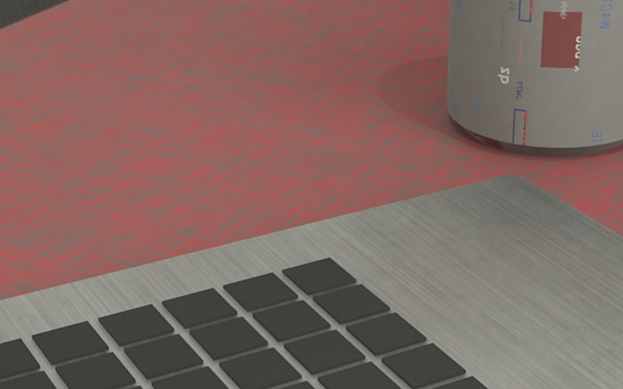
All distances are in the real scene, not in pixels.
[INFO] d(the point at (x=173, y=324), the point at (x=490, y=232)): 11 cm
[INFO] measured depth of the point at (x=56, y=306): 42 cm
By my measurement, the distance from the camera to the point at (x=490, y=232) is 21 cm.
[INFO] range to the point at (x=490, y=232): 21 cm
